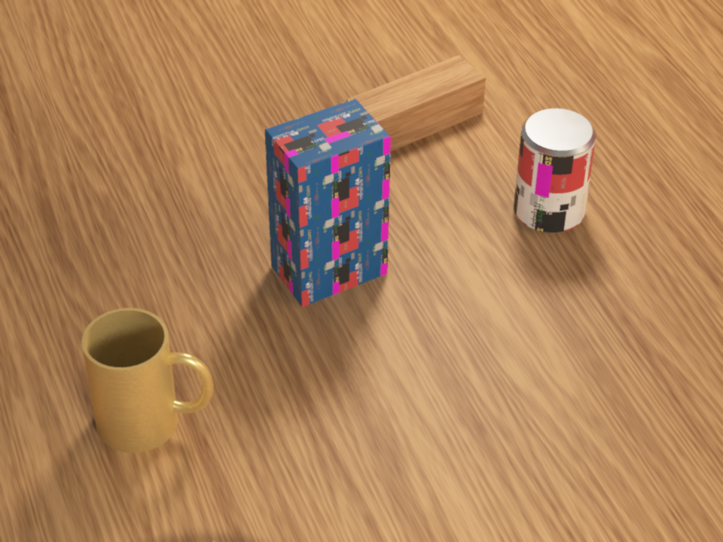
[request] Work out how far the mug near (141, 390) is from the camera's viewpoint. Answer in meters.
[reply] 1.29 metres
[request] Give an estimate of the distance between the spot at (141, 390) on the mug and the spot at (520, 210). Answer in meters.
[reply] 0.47 metres
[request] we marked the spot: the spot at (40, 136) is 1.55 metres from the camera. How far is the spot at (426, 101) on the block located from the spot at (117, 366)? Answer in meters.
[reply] 0.45 metres
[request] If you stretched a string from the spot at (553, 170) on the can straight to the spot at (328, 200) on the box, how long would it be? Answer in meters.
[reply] 0.22 metres
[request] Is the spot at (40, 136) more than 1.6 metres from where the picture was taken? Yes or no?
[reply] No
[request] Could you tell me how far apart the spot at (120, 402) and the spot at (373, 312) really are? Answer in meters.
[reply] 0.27 metres
